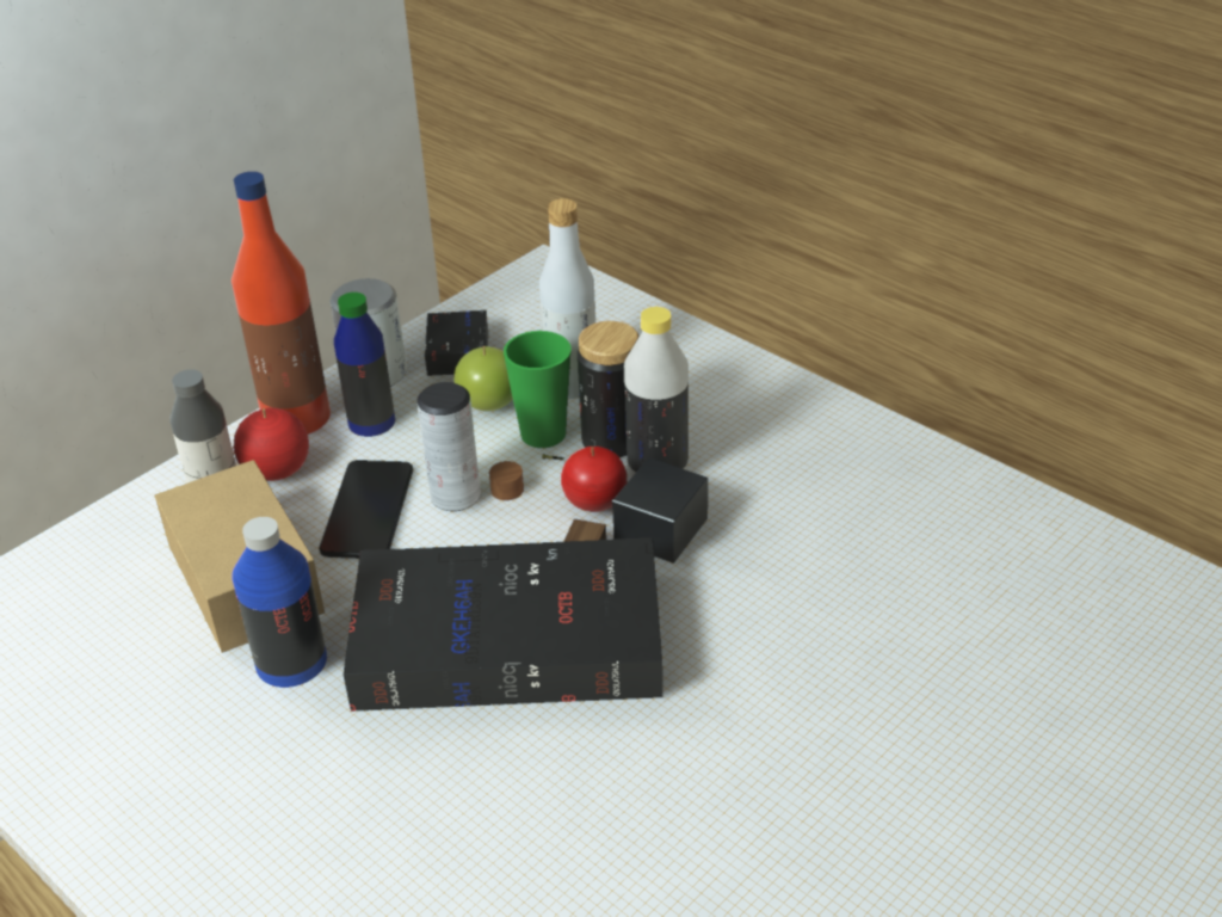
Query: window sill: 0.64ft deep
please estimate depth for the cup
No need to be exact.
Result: The camera is separated from the cup by 5ft.
